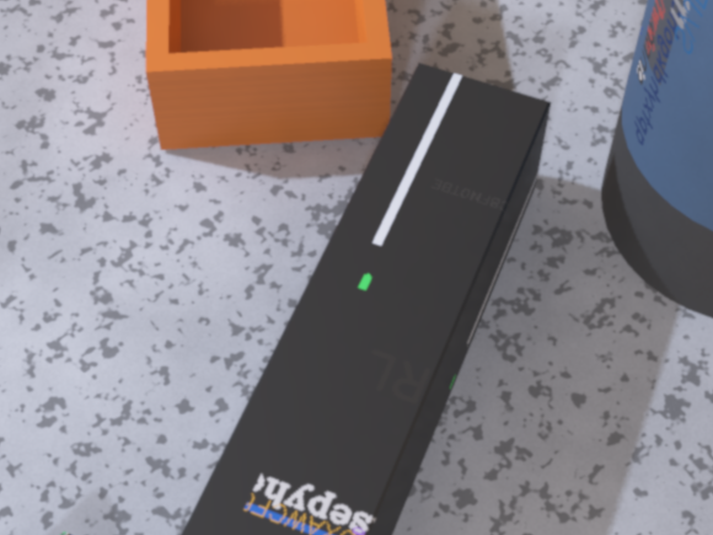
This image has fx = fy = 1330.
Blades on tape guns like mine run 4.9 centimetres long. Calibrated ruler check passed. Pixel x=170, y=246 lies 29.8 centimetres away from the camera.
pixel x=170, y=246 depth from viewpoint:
29.8 centimetres
